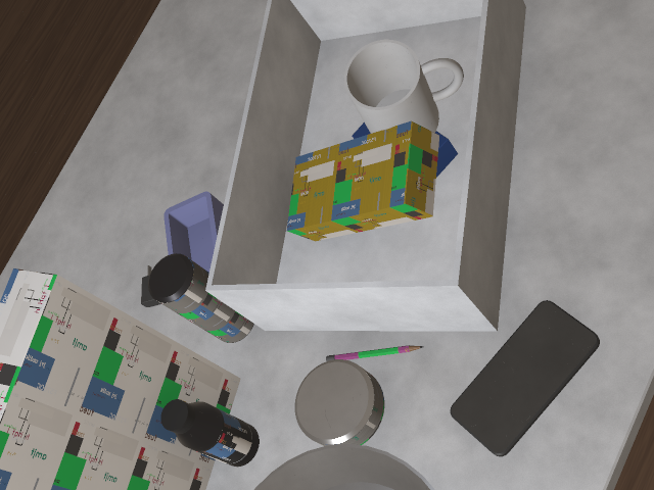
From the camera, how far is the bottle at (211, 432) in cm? 89.2
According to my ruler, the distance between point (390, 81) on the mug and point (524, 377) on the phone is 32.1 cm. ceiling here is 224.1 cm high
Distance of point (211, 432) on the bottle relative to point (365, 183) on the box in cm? 27.1
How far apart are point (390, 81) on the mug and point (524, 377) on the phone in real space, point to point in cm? 32.1
